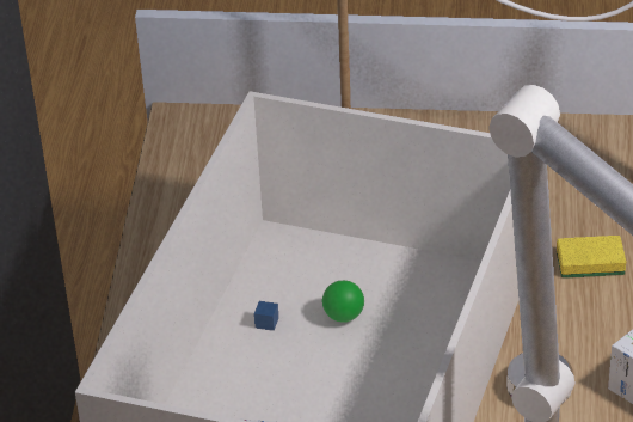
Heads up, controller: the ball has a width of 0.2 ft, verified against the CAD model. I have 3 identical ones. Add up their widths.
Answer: 0.6 ft.
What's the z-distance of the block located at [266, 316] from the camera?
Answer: About 10 ft.
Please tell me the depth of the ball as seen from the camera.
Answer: About 10 ft.
